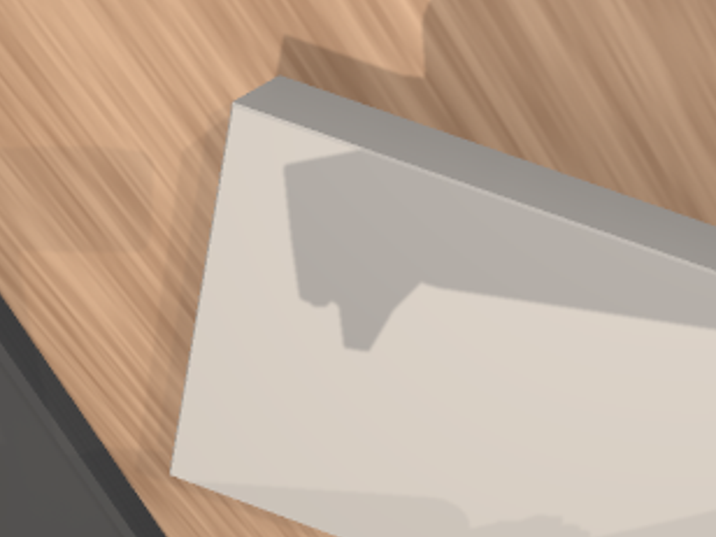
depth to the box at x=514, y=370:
9 inches.
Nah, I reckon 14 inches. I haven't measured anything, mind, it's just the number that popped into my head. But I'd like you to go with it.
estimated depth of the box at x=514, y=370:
9 inches.
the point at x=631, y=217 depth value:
8 inches.
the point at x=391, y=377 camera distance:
9 inches.
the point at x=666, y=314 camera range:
8 inches.
